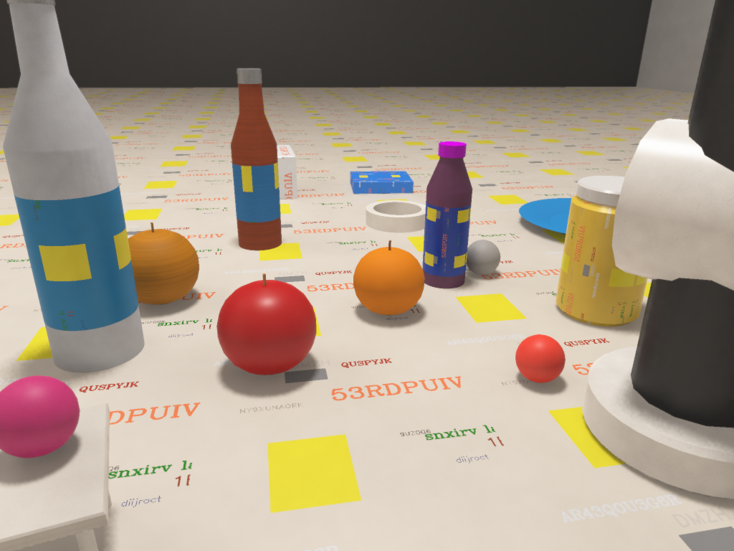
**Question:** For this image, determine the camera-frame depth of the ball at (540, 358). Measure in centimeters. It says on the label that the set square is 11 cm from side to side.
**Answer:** Measured from the camera, the ball at (540, 358) is 44.4 cm away.

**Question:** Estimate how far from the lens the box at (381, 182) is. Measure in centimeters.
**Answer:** The camera sees the box at (381, 182) at a depth of 104.7 cm.

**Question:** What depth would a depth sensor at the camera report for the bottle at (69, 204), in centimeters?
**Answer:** The scene depth at the bottle at (69, 204) is 41.9 cm.

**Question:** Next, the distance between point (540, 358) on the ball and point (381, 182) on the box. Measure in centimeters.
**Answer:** Point (540, 358) on the ball and point (381, 182) on the box are 65.9 cm apart.

